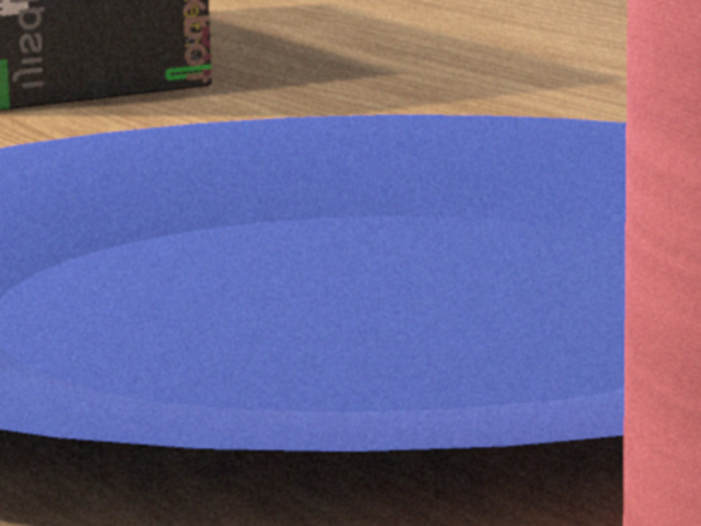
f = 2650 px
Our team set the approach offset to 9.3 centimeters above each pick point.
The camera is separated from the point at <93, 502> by 35.9 centimeters.
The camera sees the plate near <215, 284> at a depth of 45.6 centimeters.
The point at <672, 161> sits 27.7 centimeters from the camera.
